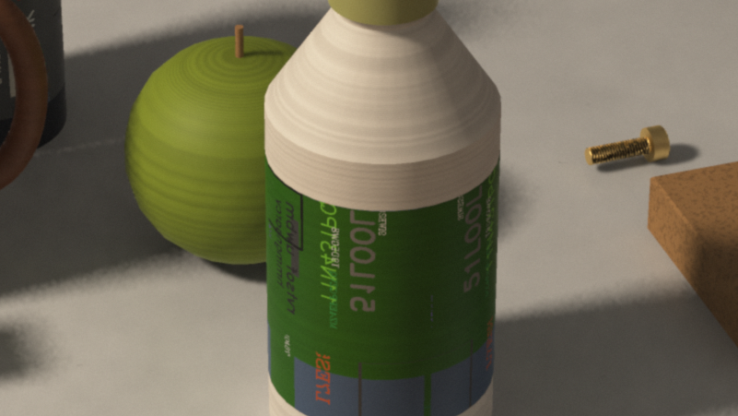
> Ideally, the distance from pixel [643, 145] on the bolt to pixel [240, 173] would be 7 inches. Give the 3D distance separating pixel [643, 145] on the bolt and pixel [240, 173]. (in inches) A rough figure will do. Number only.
6
